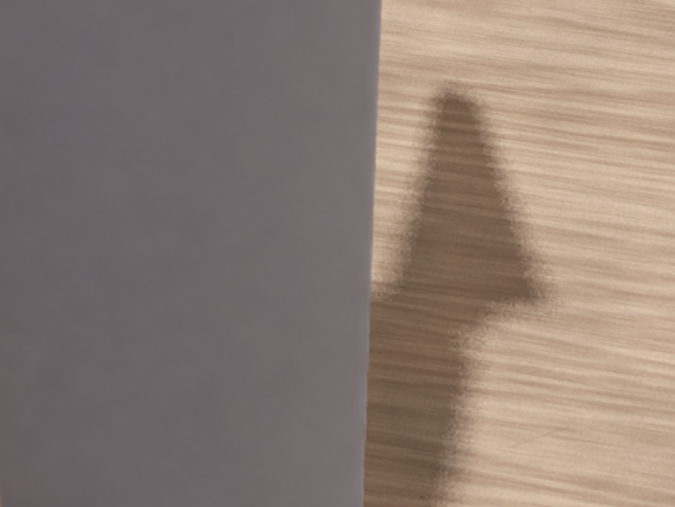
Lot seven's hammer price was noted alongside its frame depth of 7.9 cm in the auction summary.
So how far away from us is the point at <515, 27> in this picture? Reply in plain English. Maybe 86 cm.
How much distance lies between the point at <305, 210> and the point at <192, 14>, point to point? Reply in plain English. Roughly 4.5 cm.
